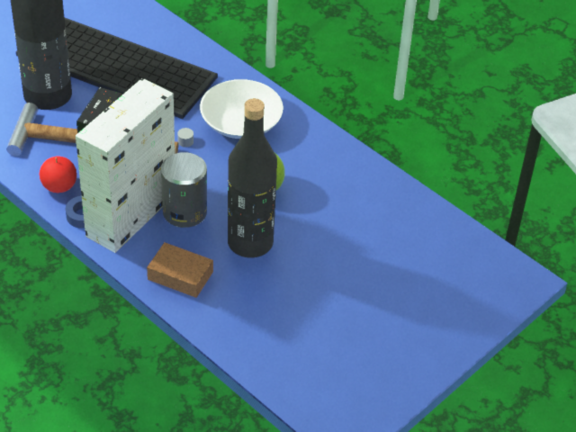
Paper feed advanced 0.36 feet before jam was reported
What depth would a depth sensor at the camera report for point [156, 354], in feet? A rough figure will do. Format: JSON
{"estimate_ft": 10}
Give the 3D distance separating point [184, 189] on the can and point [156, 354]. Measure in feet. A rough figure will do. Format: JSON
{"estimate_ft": 3}
